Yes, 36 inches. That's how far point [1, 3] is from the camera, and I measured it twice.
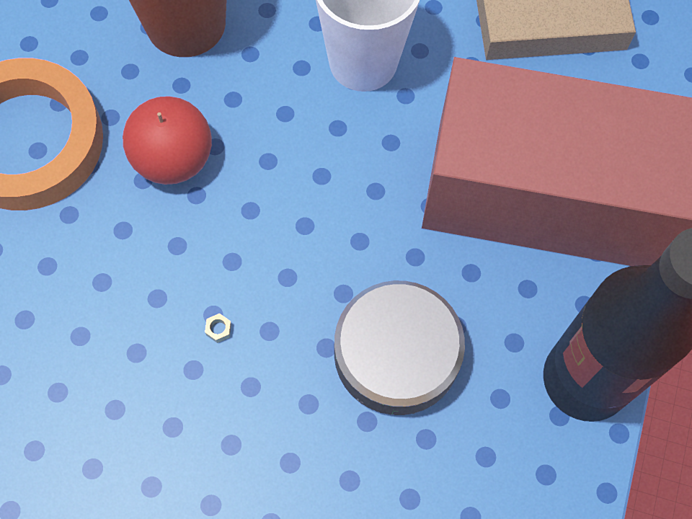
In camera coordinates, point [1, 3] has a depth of 36 inches.
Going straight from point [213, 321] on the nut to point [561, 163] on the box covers 11.3 inches.
